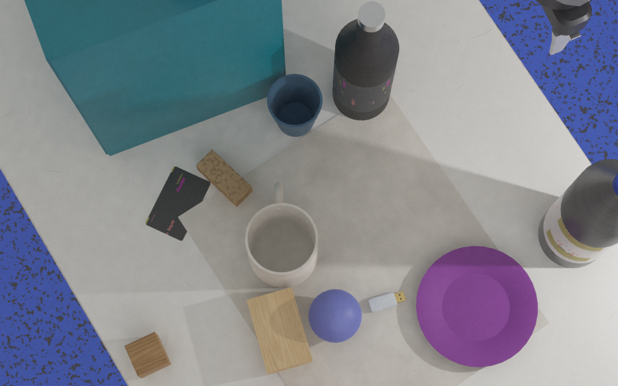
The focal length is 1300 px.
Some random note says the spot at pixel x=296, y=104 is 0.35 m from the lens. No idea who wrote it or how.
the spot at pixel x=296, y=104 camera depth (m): 1.72
